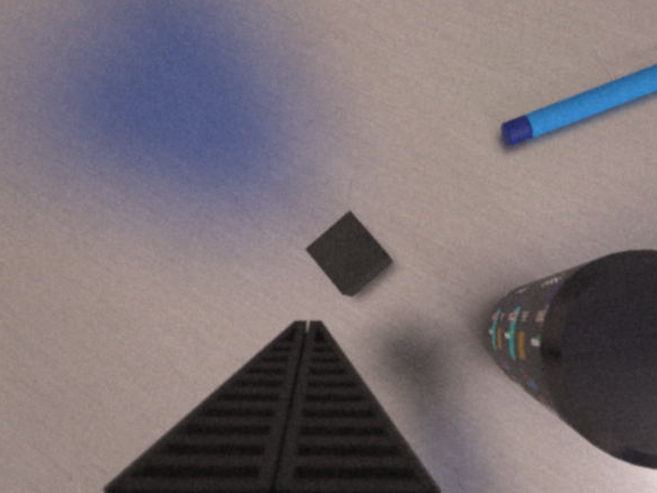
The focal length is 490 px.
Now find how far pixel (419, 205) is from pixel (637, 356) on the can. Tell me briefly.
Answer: Somewhere around 161 mm.
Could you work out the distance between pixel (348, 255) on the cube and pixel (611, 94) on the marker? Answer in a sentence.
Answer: They're about 157 mm apart.
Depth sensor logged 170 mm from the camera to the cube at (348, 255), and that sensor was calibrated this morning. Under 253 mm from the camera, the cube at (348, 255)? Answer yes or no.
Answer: yes
